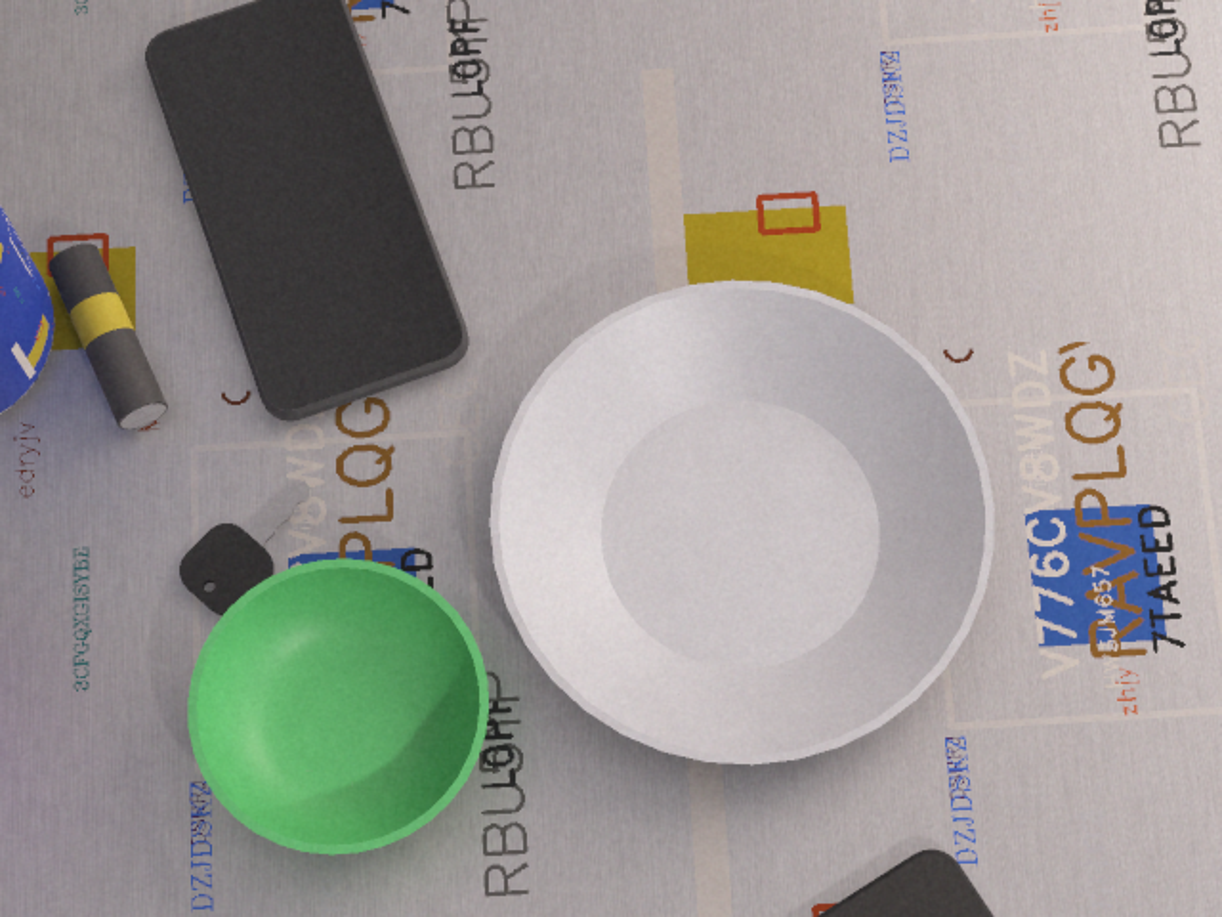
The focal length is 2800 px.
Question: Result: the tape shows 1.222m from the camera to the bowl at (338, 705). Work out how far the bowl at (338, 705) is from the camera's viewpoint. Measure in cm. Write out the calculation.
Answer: Depth = 122.2 cm (your figure)
Answer: 122.2 cm
